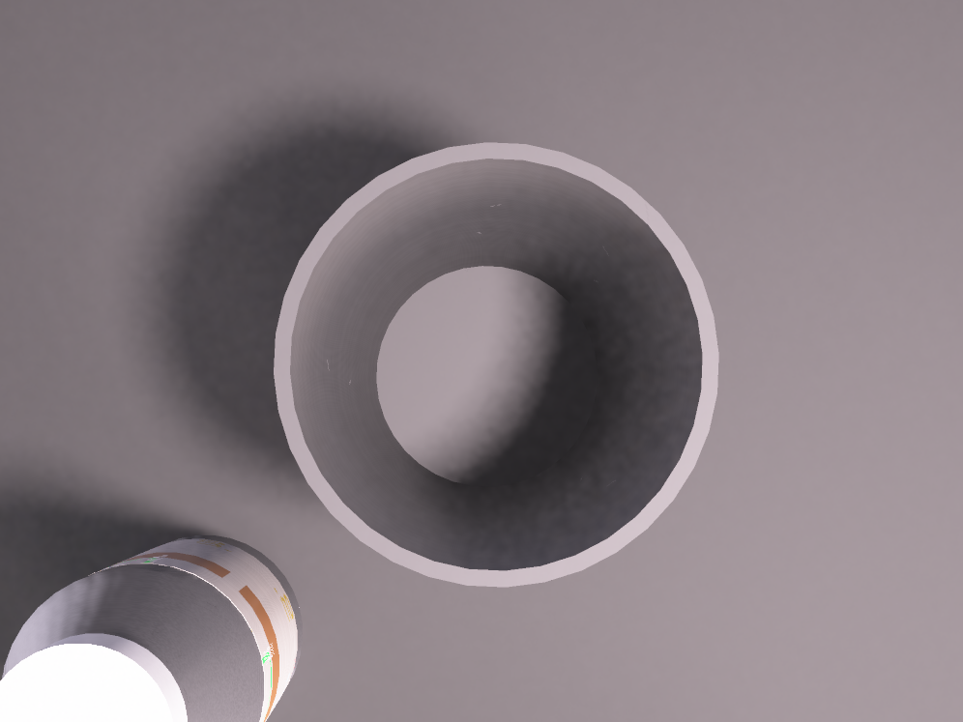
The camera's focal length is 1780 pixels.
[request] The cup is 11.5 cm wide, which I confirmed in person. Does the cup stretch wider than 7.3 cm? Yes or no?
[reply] yes
